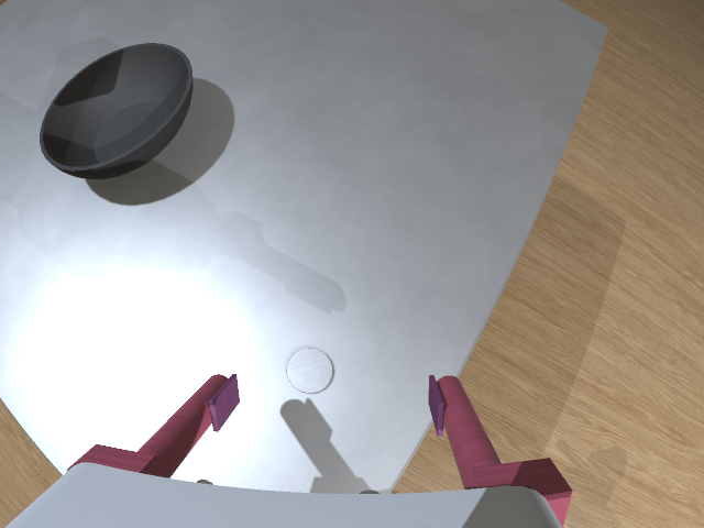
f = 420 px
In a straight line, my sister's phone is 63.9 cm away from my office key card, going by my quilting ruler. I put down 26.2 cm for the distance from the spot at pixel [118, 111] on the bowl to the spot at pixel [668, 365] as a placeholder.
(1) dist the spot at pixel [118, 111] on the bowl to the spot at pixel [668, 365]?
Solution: About 122.3 cm
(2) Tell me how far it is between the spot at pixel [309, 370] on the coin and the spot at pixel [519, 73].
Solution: About 29.2 cm
